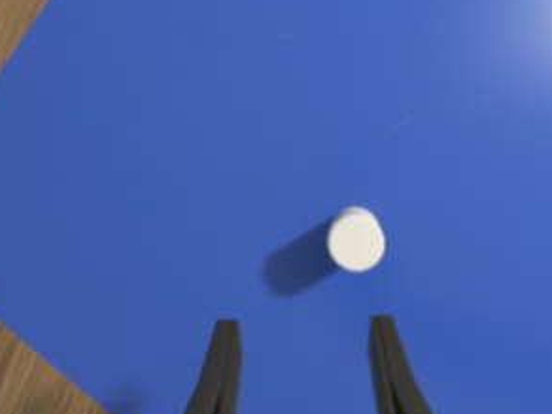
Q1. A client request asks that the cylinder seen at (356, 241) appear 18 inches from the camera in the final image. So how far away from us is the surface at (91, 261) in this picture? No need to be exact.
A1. ~11 inches

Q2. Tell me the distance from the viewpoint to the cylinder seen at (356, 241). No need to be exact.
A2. ~8 inches

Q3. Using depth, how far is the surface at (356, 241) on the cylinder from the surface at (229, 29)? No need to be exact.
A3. ~6 inches

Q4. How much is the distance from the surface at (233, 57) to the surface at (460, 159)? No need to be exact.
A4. ~6 inches

